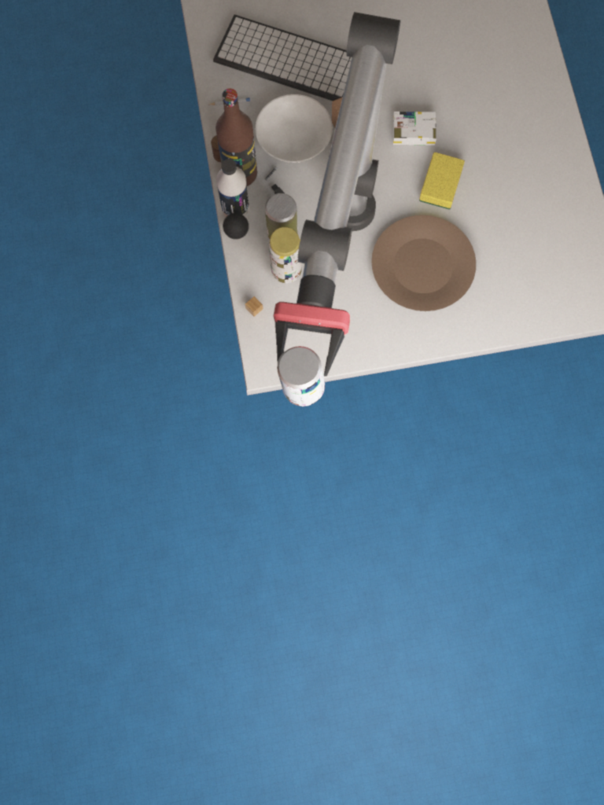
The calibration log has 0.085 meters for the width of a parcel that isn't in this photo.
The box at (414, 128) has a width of 0.1 meters.
